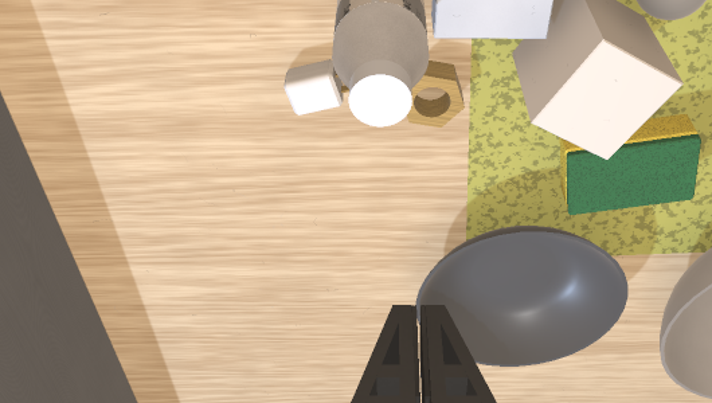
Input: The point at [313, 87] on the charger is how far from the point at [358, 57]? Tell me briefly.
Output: approx 0.118 meters
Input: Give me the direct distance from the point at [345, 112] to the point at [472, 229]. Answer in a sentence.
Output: The distance is about 0.152 meters.
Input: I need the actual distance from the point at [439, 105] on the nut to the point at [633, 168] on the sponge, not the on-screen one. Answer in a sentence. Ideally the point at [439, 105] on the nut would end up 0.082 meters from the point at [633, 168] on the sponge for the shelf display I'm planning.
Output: They're about 0.142 meters apart.
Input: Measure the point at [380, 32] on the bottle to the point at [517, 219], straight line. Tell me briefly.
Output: Close to 0.267 meters.
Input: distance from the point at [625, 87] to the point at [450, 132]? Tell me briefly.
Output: Somewhere around 0.147 meters.
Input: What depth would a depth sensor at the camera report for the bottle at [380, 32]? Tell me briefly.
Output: Depth: 0.338 meters.
